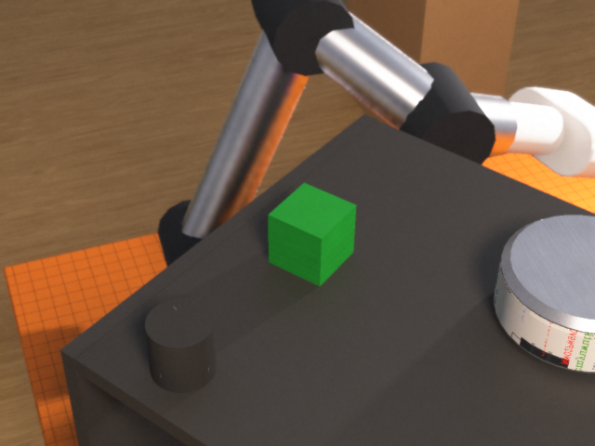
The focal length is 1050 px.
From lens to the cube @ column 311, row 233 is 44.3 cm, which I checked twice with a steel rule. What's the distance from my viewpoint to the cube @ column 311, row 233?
You said it's 44.3 cm.
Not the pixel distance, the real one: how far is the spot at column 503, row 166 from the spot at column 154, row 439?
It comes to 66.5 cm.
